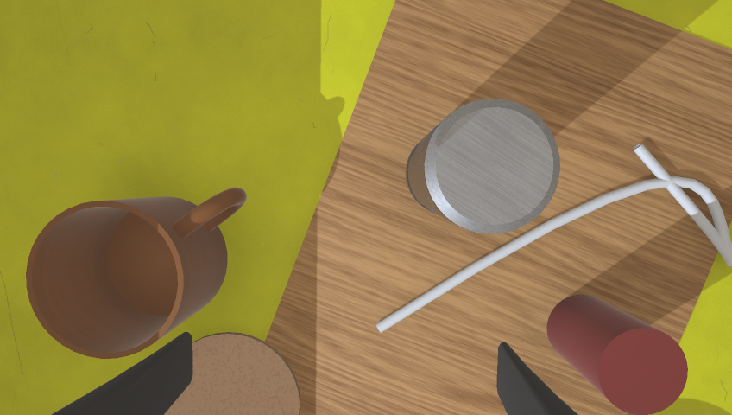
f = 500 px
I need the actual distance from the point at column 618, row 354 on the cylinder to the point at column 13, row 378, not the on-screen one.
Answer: roughly 37.8 cm
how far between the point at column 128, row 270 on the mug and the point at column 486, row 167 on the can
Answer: 25.2 cm
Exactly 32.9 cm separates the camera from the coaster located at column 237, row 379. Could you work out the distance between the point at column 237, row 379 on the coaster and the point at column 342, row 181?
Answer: I get 14.6 cm.
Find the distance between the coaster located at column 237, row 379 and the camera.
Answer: The stated value is 32.9 cm.
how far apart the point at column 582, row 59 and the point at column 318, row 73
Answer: It comes to 16.8 cm.
